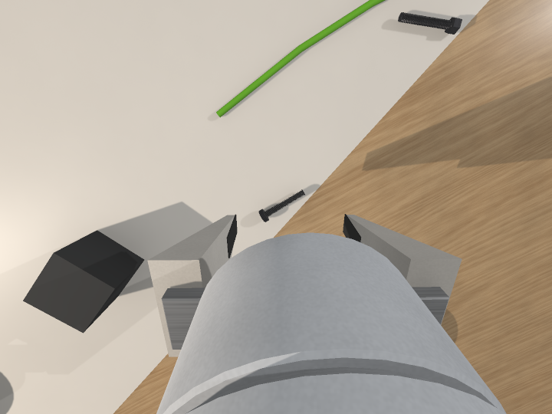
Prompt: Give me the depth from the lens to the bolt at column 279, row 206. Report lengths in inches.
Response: 8.3 in

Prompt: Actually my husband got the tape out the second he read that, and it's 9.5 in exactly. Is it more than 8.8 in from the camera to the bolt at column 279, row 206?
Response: Yep

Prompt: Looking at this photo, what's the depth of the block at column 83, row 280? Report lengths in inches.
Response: 8 in

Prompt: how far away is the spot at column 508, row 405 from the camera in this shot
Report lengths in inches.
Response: 13.1 in

